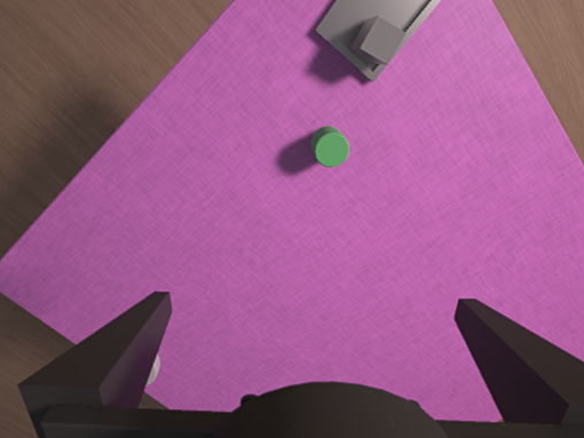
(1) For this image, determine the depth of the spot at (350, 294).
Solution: About 558 mm.
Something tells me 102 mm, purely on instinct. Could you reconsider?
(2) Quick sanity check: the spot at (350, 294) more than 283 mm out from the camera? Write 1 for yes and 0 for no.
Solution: 1
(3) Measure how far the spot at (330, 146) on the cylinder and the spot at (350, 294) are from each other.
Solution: Just about 240 mm.
